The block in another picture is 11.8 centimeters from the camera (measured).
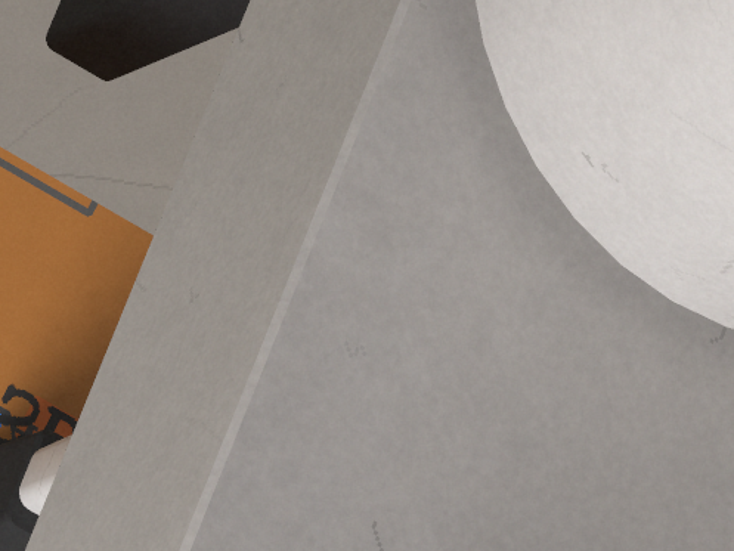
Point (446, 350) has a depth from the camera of 67.3 centimeters.
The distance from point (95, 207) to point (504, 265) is 11.6 centimeters.
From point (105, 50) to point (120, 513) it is 14.9 centimeters.
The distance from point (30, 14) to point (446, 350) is 69.8 centimeters.
